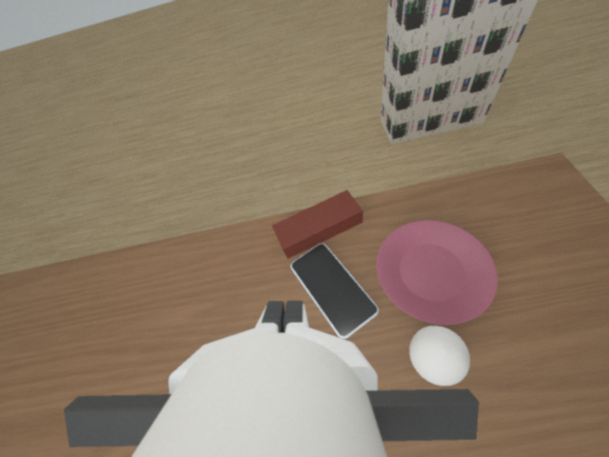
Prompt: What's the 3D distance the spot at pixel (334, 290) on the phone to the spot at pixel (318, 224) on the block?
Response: Approximately 11.1 cm

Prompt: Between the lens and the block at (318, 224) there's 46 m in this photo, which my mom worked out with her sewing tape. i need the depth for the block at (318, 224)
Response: About 46.2 cm, going by the photo. Is 46 m a typo?

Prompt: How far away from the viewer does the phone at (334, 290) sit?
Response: Approximately 43 cm

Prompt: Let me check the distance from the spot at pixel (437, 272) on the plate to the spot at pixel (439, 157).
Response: Approximately 132.9 cm

